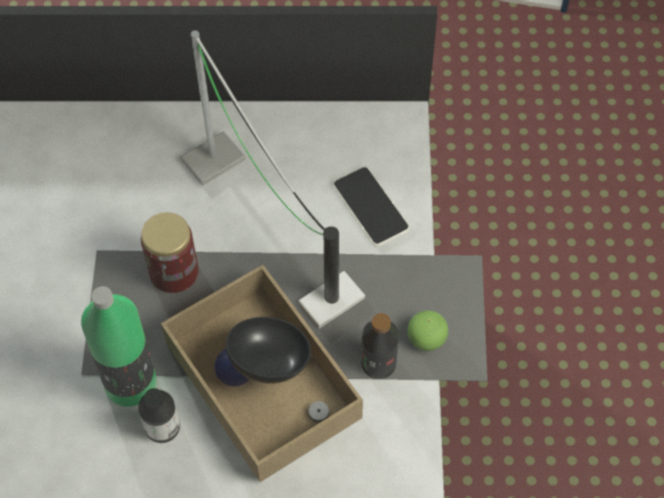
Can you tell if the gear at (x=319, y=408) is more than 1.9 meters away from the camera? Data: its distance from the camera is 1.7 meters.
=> nope
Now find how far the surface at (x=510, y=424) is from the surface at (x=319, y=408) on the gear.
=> 0.8 meters
